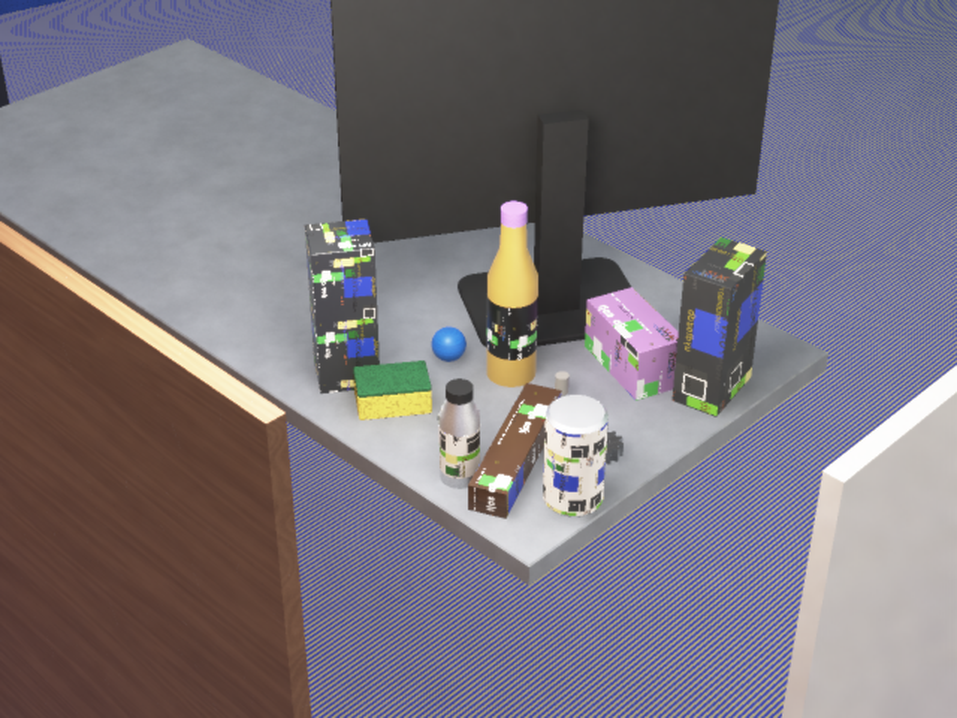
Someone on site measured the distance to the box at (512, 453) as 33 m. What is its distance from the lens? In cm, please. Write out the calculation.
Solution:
33 m can't be right, so I'll go by the picture.
True span ≈ 5.4 cm
Edge pixels: (494, 439), (536, 461)
Span in the image = √((536 − 494)² + (461 − 439)²) = 47 px
Focal length ≈ 1600 px
Distance from the camera = focal length × true span / span in the image = 1600 × 5.4 / 47 = 183.8 cm
